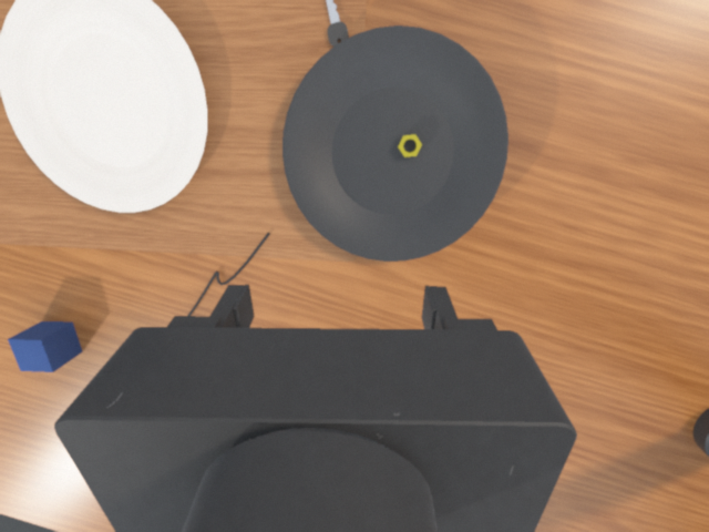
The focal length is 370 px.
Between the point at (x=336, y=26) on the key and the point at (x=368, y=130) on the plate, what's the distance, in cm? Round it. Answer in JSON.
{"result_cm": 9}
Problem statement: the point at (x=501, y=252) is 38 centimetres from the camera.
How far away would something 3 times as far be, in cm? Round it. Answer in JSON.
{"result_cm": 114}
